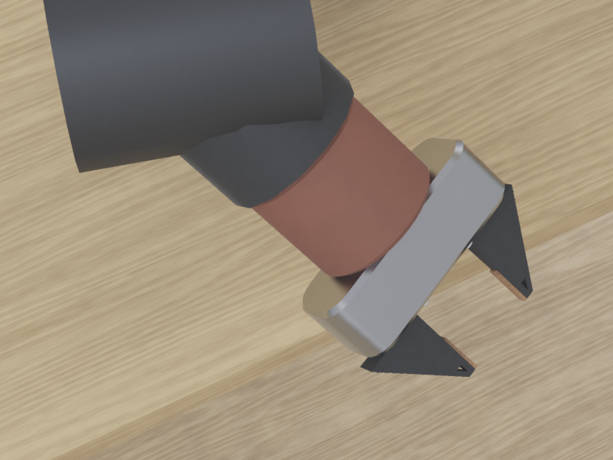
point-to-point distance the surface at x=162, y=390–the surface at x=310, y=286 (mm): 157
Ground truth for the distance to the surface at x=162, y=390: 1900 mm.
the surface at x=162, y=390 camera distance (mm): 1900
